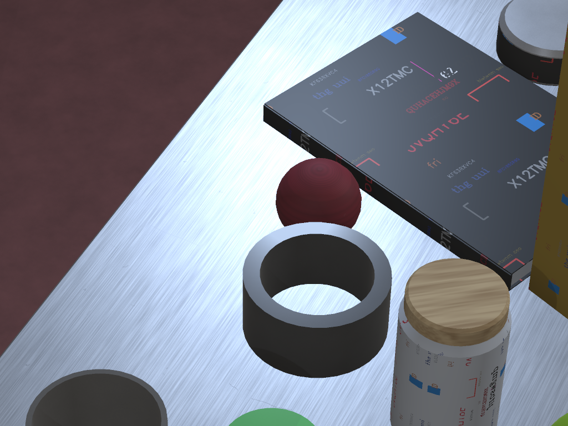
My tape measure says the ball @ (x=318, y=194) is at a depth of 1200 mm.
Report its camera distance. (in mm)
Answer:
The camera is 1200 mm from the ball @ (x=318, y=194).
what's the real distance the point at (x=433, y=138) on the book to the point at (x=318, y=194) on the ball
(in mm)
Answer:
128 mm
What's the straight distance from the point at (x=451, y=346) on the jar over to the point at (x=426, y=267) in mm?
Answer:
51 mm
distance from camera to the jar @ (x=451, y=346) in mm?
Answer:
That's 1041 mm.
